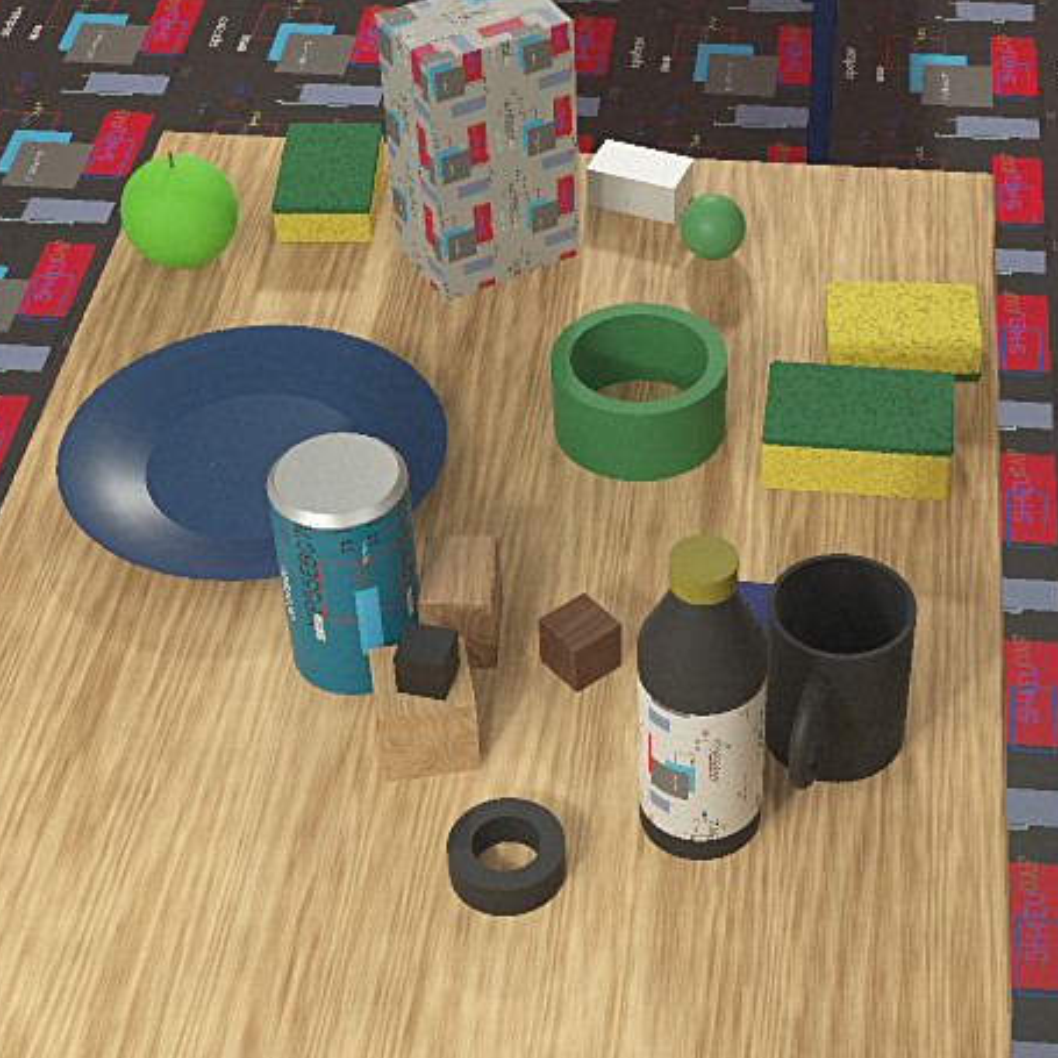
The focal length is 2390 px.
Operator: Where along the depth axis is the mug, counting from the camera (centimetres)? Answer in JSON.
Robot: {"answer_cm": 109.8}
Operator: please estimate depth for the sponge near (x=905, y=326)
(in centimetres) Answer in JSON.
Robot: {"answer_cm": 135.1}
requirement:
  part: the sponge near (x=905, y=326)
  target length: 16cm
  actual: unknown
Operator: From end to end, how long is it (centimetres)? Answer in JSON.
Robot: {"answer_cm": 8.9}
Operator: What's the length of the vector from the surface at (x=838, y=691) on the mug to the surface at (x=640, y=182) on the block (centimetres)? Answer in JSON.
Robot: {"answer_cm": 47.1}
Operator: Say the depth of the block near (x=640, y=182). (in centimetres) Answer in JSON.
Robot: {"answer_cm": 145.9}
